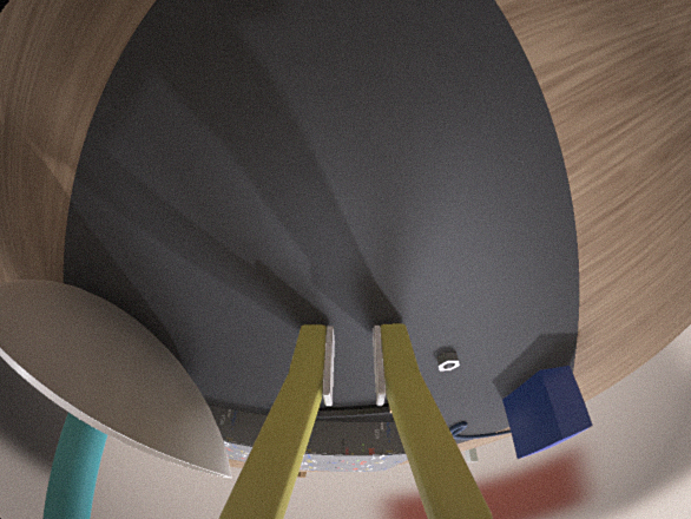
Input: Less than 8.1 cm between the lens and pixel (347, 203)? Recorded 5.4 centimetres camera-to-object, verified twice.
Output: Yes
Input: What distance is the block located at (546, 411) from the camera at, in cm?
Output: 9.7 cm
